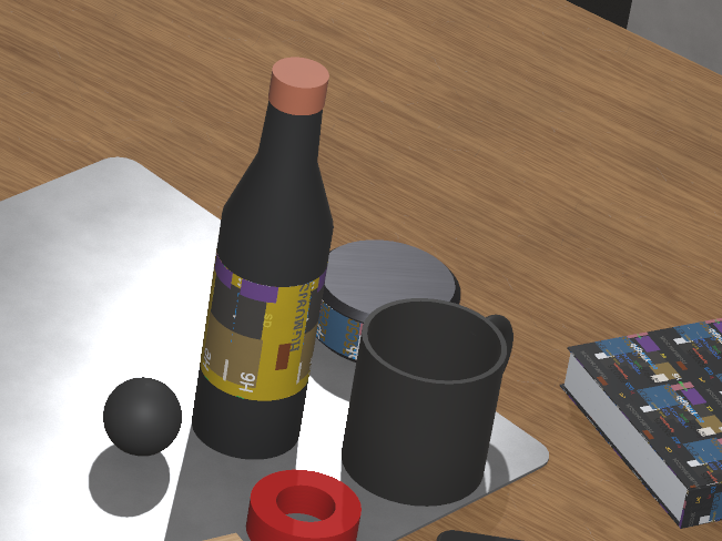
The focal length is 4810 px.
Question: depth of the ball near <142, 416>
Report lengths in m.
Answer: 2.58m

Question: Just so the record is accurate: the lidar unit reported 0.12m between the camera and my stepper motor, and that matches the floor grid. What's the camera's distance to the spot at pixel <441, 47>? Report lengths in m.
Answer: 3m

